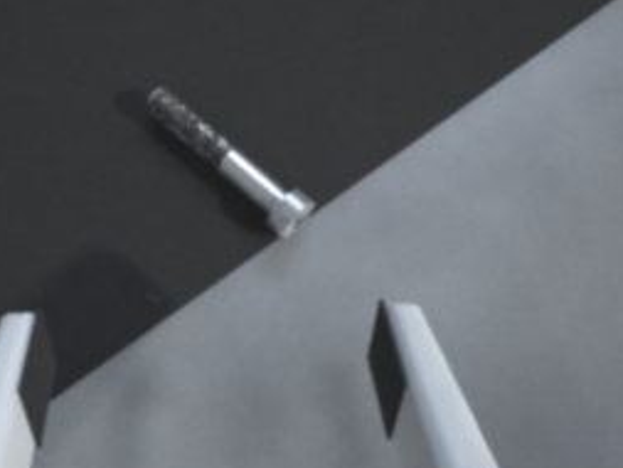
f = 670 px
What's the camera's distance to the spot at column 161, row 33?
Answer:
193 millimetres
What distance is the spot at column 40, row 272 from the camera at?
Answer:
174 millimetres
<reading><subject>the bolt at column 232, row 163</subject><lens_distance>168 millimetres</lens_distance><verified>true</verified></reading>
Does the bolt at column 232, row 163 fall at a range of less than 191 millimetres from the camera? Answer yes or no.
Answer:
yes
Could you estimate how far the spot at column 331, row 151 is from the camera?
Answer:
181 millimetres
